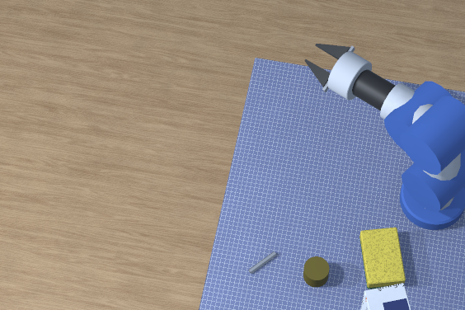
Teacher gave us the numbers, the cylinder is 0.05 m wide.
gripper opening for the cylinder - 0.05 m.
